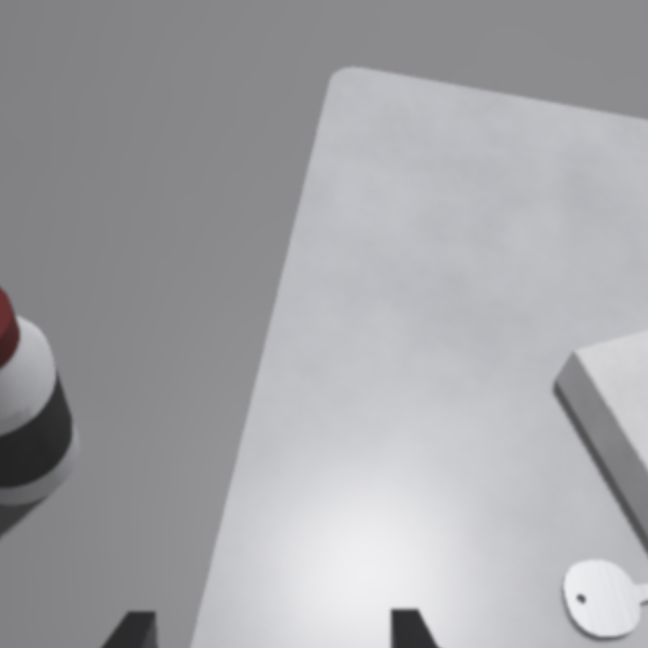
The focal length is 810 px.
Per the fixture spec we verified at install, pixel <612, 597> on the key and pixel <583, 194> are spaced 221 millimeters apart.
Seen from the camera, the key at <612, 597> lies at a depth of 312 millimeters.
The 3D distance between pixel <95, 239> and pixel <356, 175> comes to 140 millimeters.
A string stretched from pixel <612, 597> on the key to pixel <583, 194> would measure 221 millimeters.
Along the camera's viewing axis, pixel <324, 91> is 473 millimeters out.
